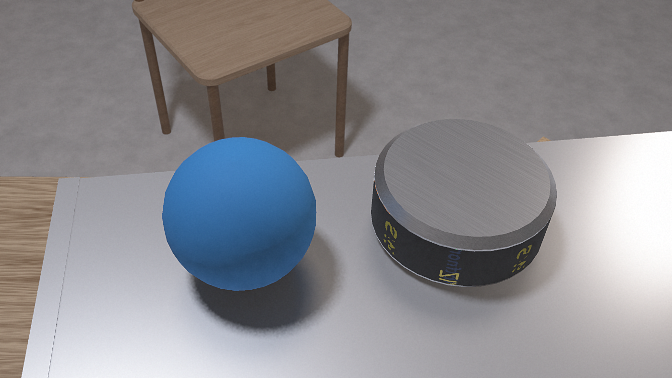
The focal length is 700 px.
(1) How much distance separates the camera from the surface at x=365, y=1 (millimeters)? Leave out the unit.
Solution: 2681
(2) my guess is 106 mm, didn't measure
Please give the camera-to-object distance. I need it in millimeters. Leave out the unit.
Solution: 2681
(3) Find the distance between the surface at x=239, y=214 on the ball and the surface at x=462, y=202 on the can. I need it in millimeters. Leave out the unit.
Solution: 102
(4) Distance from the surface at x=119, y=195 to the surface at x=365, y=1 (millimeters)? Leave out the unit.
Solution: 2447
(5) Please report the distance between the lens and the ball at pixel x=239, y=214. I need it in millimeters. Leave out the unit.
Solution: 272
